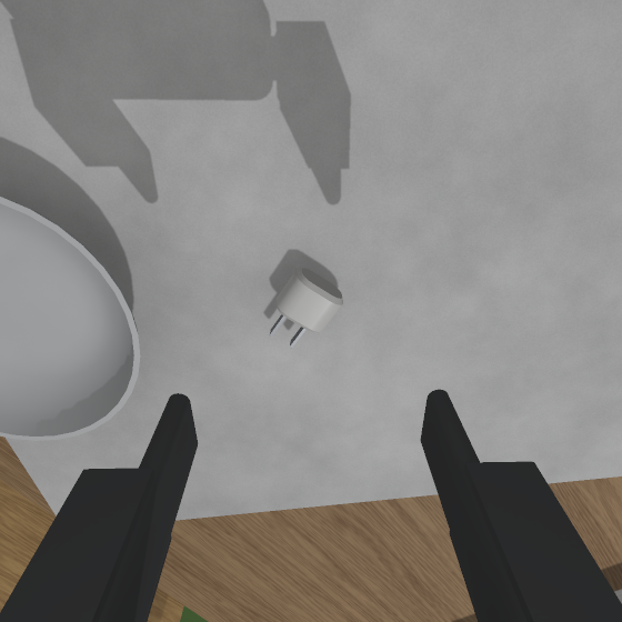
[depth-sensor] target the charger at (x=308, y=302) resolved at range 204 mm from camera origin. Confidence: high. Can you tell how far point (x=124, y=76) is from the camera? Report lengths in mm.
179 millimeters
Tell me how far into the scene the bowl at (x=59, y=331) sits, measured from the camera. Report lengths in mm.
232 millimeters
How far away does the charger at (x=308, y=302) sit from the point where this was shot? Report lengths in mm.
204 millimeters
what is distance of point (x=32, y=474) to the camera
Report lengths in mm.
289 millimeters
